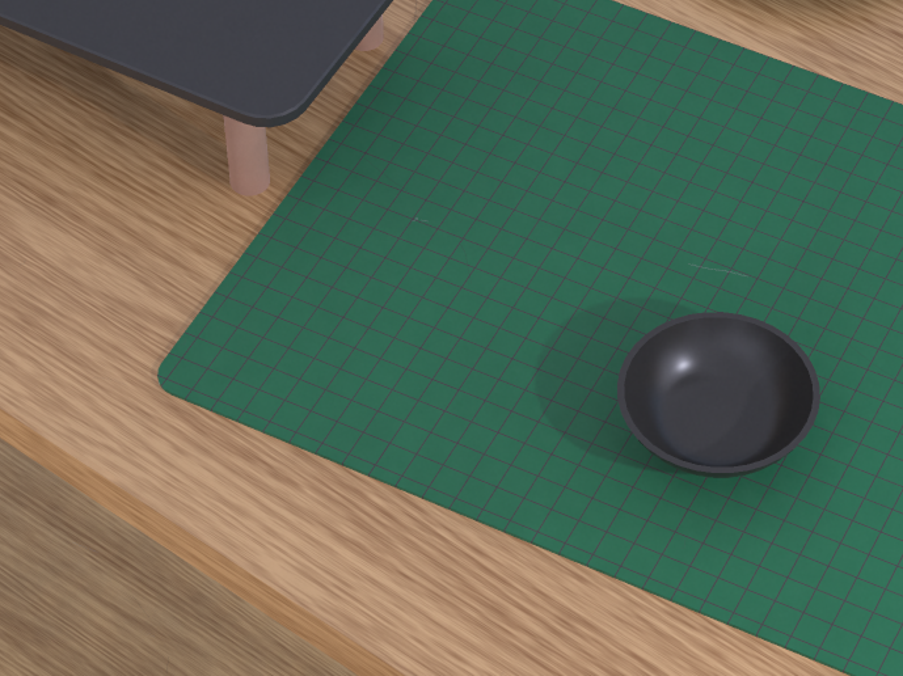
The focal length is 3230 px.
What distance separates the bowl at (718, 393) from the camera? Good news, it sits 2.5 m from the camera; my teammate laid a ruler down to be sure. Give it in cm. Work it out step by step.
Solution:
Depth: about 250.0 cm (as stated)
Answer: 250.0 cm
